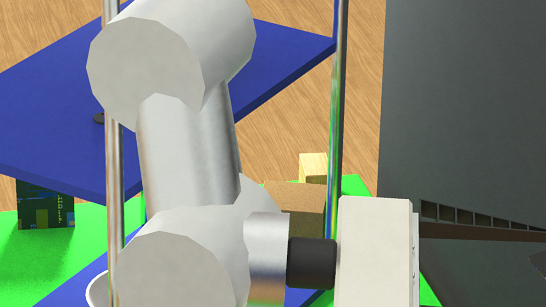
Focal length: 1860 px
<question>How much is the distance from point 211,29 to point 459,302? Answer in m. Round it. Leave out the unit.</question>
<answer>0.8</answer>
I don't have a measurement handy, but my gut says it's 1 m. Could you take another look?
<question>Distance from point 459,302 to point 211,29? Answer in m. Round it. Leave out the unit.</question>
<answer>0.8</answer>
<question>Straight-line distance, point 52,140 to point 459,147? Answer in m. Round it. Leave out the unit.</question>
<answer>0.5</answer>
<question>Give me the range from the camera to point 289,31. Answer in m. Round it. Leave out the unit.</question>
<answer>2.1</answer>
